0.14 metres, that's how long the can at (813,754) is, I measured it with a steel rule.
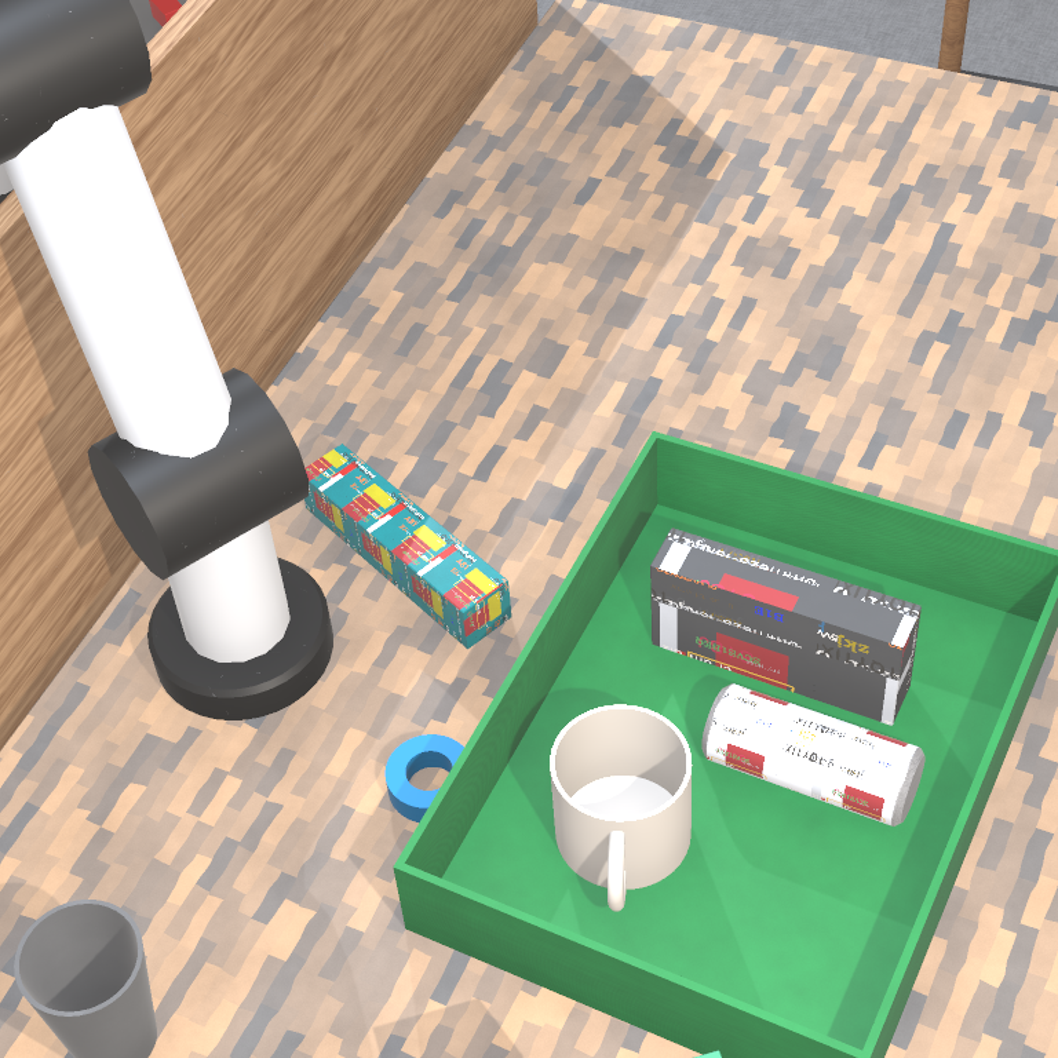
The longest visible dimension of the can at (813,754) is 0.14 metres.
